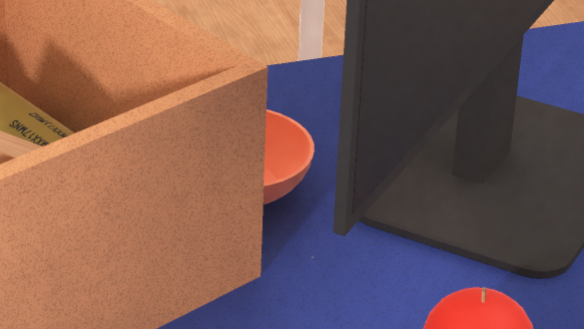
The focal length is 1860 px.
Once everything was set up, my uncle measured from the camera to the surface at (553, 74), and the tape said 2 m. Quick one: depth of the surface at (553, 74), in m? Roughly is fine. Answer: 2 m
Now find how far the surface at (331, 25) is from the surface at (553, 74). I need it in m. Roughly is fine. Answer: 2 m
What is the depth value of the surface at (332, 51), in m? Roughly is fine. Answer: 3.8 m
